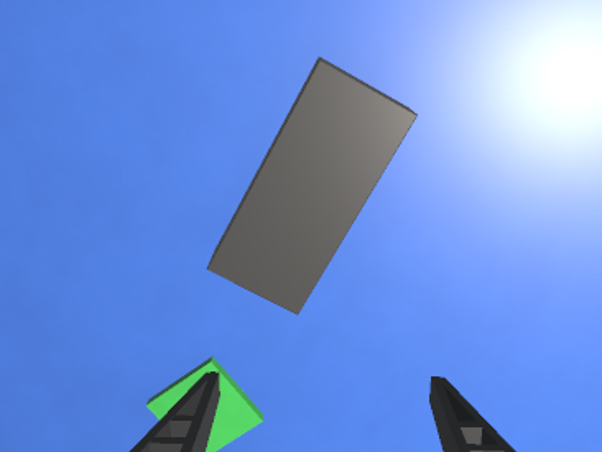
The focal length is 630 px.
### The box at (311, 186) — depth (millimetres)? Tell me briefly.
Roughly 408 mm.

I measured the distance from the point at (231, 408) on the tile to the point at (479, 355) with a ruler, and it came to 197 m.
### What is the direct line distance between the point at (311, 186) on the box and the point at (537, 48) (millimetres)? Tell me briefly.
Looks like 177 mm.

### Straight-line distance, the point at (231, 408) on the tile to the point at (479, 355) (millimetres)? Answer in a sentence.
It looks closer to 197 mm, so I'd double-check that 197 m.

